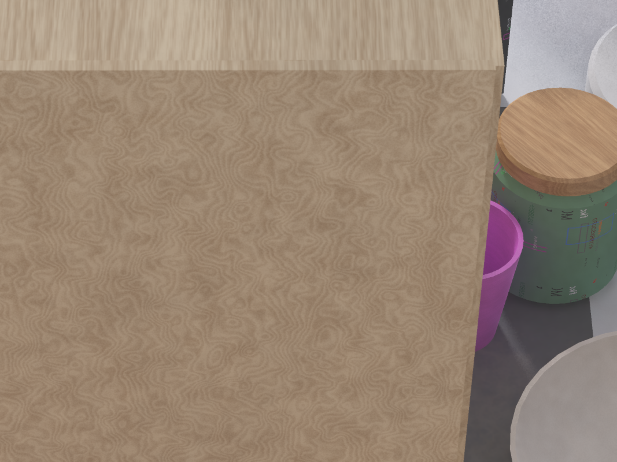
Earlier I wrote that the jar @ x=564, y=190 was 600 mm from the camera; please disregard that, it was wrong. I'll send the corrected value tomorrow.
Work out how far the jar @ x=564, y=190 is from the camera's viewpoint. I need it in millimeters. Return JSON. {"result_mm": 1568}
